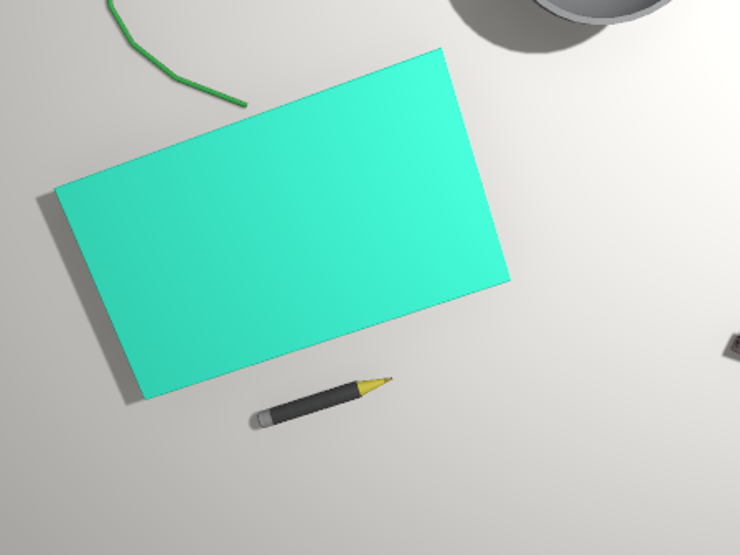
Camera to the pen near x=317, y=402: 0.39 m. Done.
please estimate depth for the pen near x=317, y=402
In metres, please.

0.39 m

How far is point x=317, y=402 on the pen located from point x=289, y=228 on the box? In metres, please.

0.108 m

